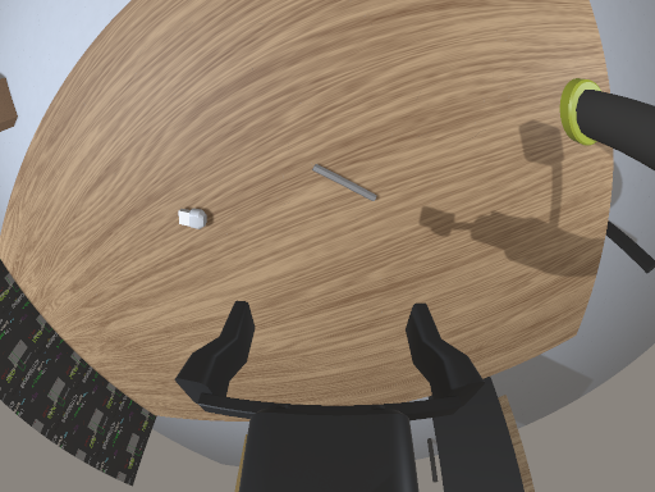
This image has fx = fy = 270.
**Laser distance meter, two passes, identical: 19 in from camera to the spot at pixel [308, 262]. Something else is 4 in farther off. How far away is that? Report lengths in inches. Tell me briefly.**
It works out to 23 in.

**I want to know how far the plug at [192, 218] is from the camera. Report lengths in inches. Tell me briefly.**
The camera is 16.4 in from the plug at [192, 218].

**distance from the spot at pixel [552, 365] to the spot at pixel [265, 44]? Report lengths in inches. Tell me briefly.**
I get 150.9 in.

